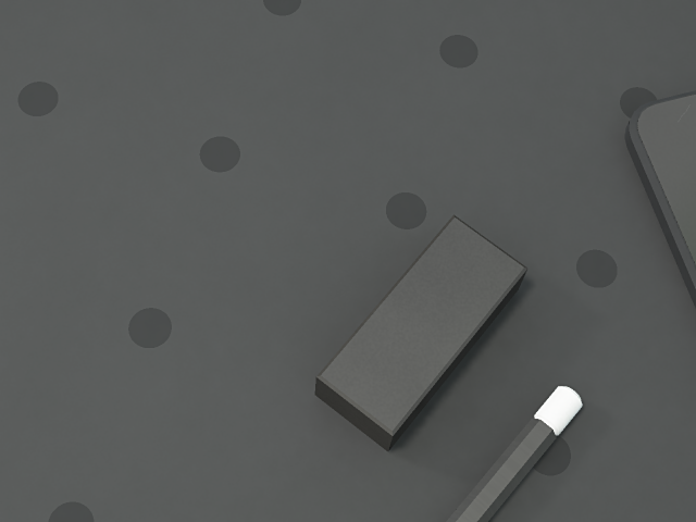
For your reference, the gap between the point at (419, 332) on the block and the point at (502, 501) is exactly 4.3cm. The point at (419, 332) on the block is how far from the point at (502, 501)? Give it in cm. 4.3
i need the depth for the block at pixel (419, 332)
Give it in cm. 29.7
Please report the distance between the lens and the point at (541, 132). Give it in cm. 33.7
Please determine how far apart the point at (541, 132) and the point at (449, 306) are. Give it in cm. 6.3
